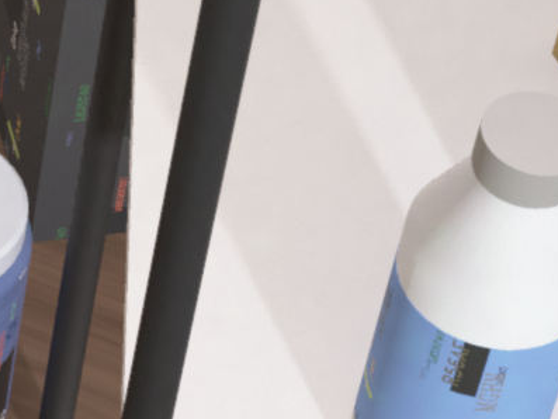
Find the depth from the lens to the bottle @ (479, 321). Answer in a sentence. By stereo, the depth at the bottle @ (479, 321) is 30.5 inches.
Relative to the camera, the bottle @ (479, 321) sits at a depth of 30.5 inches.
